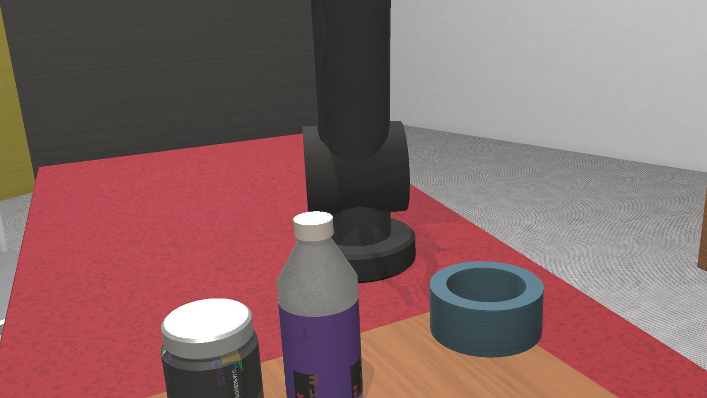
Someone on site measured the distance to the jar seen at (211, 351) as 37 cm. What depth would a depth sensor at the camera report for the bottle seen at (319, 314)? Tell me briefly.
Seen from the camera, the bottle seen at (319, 314) lies at a depth of 44.4 cm.
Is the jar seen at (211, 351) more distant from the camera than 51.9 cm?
no
